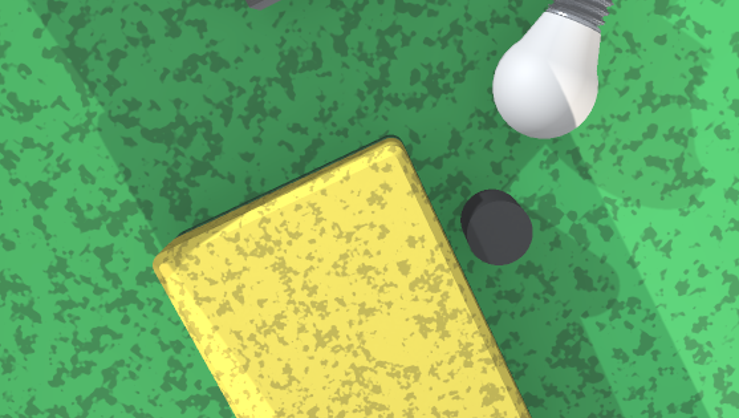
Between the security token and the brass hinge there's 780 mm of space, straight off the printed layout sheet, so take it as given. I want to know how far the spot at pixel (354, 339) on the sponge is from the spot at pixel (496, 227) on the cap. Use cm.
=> ~4.2 cm.
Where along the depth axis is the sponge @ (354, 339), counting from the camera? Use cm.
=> ~19.2 cm.
